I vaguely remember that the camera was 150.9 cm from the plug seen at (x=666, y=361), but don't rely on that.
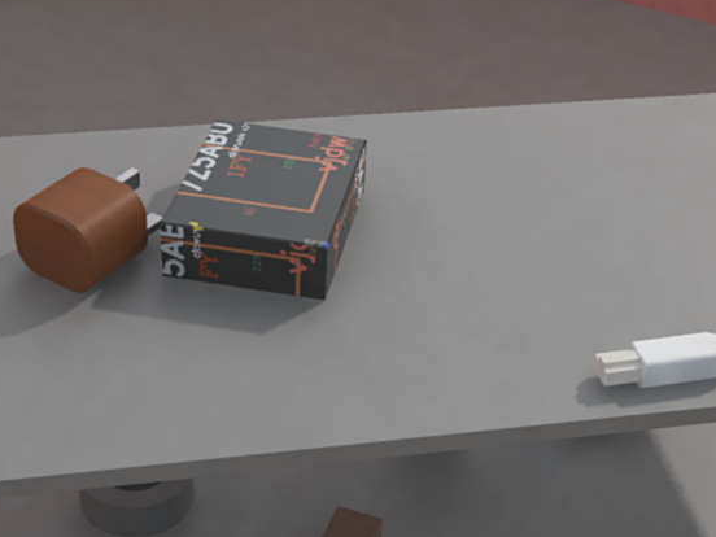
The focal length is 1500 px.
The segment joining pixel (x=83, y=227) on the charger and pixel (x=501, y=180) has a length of 20.4 cm.
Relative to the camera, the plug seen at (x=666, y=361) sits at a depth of 57.4 cm.
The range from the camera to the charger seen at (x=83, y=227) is 59.4 cm.
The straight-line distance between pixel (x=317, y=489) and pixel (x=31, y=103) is 270.7 cm.
